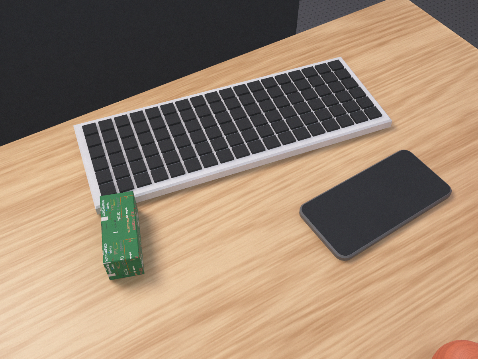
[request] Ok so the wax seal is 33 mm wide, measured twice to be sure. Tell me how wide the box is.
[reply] 36 mm
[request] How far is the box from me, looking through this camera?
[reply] 497 mm
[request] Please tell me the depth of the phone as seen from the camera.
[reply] 553 mm
